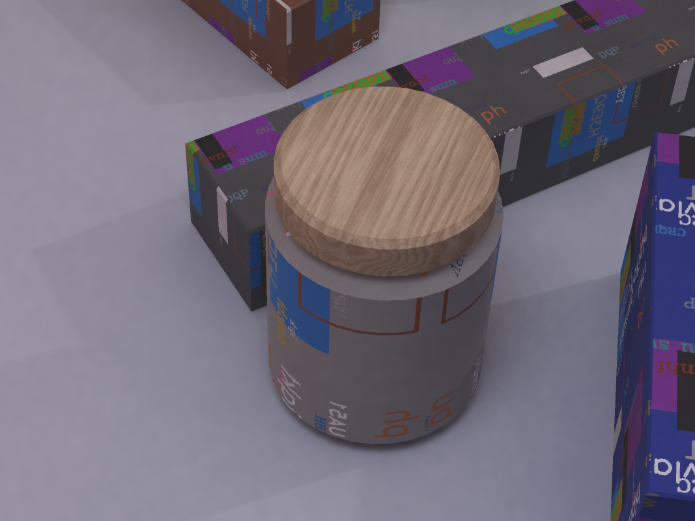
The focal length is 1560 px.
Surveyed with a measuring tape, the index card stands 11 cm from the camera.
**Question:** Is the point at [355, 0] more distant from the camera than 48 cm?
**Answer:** Yes.

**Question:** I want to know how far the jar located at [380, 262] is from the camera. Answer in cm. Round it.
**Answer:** 42 cm.

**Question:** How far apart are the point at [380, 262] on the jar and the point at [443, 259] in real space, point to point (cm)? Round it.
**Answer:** 2 cm.

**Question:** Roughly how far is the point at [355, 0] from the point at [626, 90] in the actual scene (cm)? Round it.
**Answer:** 11 cm.

